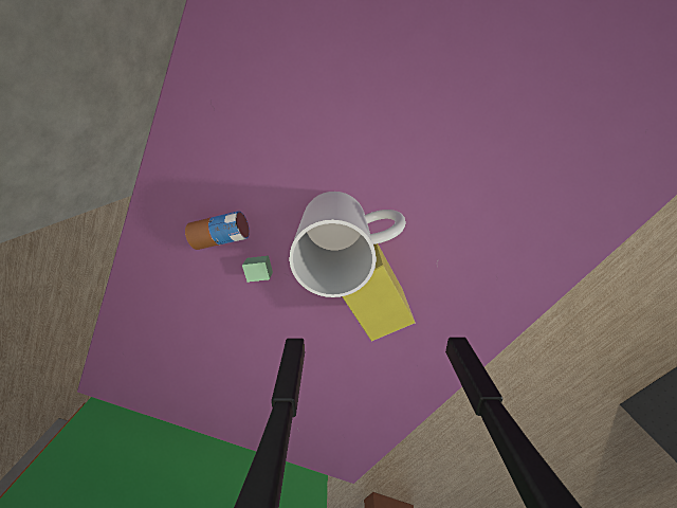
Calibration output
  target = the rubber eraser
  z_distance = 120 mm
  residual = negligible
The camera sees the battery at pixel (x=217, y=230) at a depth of 310 mm.
